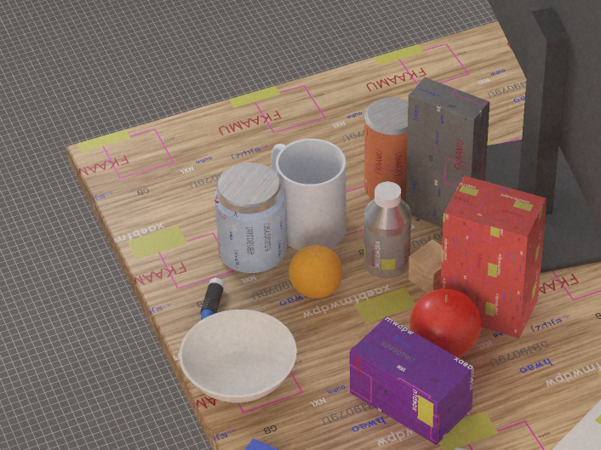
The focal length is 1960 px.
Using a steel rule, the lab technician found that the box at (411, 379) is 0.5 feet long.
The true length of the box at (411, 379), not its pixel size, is 0.5 feet.
